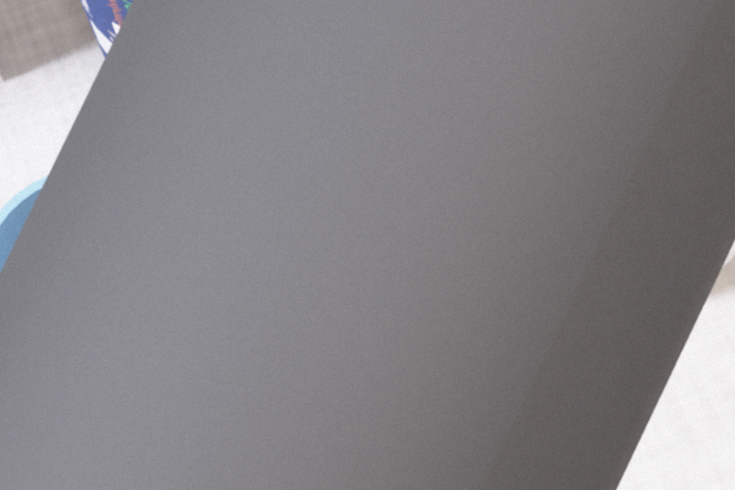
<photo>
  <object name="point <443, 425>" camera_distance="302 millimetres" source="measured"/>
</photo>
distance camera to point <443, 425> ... 302 millimetres.
